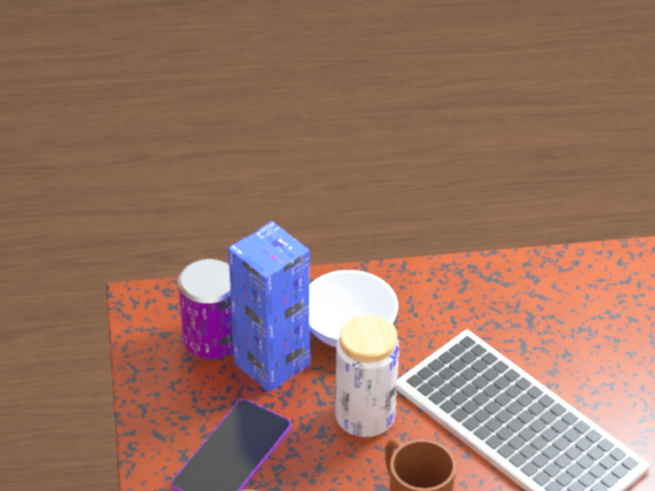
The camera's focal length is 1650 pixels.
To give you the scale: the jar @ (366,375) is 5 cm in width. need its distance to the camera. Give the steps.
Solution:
Actual size: about 5.0 cm (from the question)
Opposite edges: (336, 375), (396, 375)
Size in the image = 396 - 336 = 60 px
Depth = focal length * actual size / size in the image = 1650 * 5.0 / 60 = 137.5 cm
